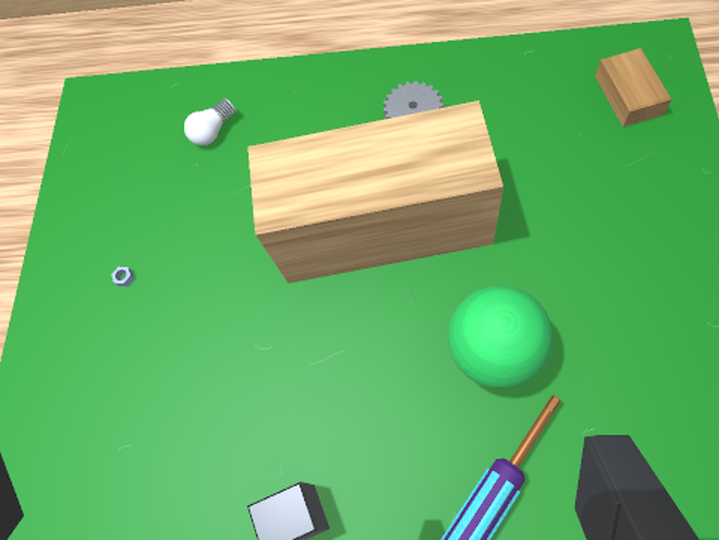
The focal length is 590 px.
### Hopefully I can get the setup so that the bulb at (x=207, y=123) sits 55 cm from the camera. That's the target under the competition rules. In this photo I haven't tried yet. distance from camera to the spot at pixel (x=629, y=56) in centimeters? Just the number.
42.6

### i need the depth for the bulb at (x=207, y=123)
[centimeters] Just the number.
45.2

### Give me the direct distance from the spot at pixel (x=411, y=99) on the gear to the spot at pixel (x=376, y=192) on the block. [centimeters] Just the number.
12.4

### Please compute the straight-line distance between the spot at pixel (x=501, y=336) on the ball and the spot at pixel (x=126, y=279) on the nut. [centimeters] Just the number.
26.9

